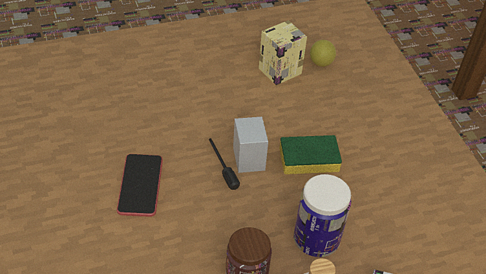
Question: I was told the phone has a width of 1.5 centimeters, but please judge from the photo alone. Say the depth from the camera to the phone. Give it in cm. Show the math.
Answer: Physical size: about 6.8 cm
Opposite edges: (121, 182), (158, 187)
Size in pixels = sqrt((158 - 121)^2 + (187 - 182)^2) = 37 px
Focal length: about 670 px
Depth = focal length * physical size / size in pixels = 670 * 6.8 / 37 = 123.1 cm
